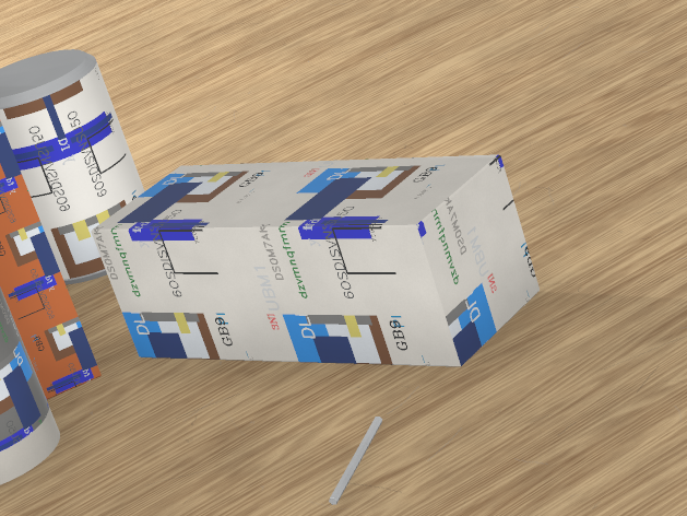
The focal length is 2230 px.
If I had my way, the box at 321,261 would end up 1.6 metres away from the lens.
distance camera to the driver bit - 0.927 metres
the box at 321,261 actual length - 0.208 metres
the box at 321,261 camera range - 0.996 metres
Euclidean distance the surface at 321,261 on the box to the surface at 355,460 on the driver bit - 0.113 metres
